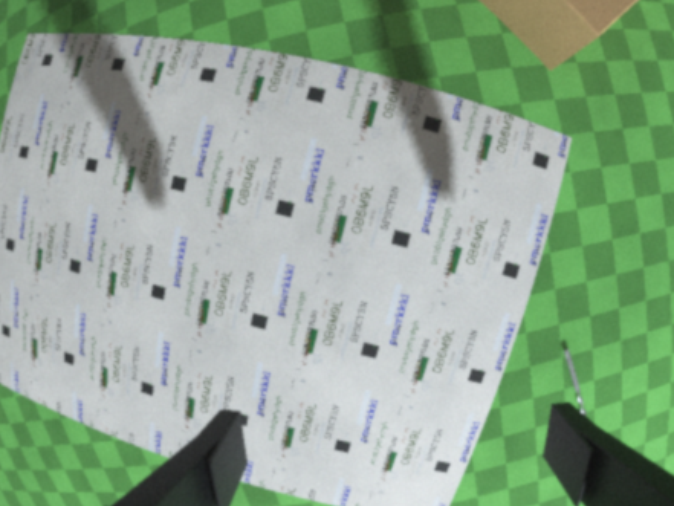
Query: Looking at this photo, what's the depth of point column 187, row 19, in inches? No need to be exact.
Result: 7 inches.
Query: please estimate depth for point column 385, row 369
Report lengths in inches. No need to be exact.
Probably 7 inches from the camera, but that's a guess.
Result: 8 inches.
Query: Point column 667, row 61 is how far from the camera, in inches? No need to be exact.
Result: 7 inches.
